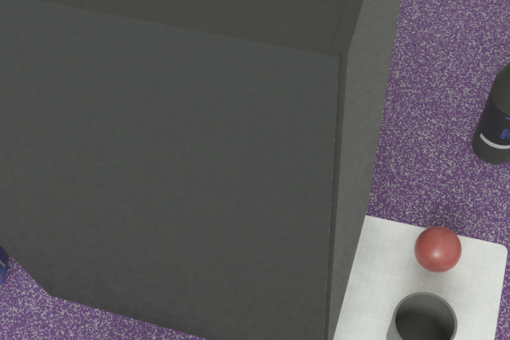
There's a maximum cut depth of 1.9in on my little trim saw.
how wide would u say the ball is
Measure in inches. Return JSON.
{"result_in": 2.2}
